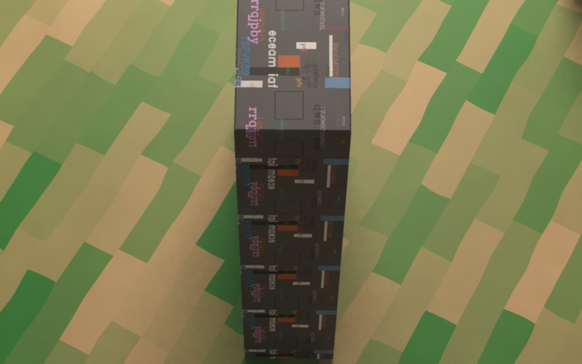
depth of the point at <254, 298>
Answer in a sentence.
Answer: The distance from the camera to the point at <254, 298> is 95cm.
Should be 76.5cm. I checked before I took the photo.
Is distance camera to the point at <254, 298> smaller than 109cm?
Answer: yes
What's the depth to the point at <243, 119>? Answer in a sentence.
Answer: The point at <243, 119> sits 62.8cm from the camera.
